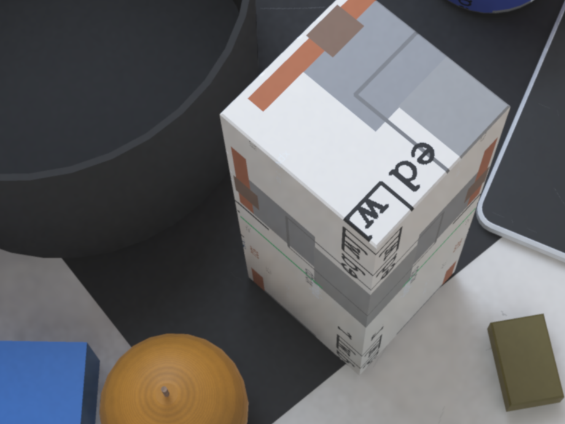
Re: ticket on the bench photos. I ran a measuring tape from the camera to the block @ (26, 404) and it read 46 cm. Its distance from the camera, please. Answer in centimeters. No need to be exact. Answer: 46 cm
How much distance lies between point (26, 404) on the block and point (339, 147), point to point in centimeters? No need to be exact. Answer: 18 cm
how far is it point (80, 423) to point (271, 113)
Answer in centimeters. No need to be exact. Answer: 16 cm
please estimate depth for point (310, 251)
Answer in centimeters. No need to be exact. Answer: 40 cm
